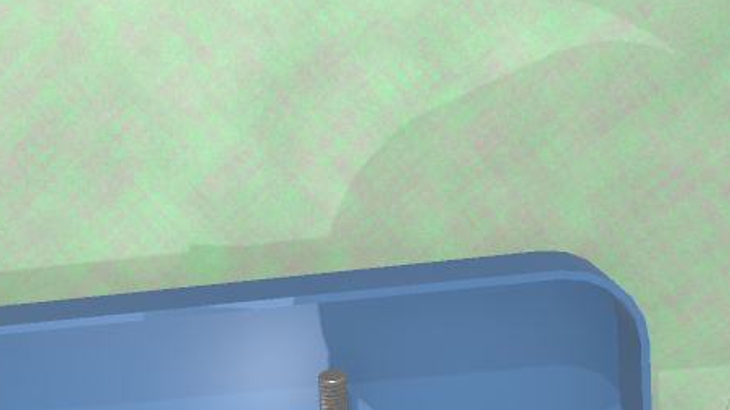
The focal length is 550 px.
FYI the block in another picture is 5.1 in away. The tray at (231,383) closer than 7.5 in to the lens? yes
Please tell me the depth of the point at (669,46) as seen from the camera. About 5.4 in.
